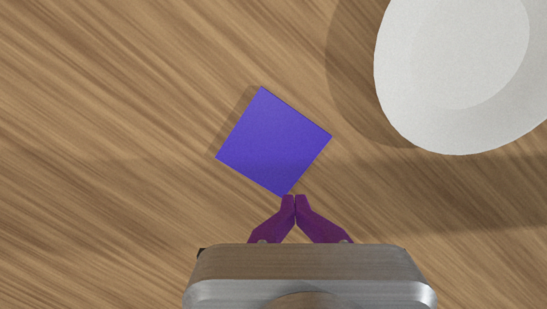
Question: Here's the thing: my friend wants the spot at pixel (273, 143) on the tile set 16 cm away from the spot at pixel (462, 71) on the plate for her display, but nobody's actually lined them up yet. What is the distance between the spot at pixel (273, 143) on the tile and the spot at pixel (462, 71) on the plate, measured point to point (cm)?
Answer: ~17 cm

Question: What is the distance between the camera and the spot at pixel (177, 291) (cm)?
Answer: ~29.7 cm

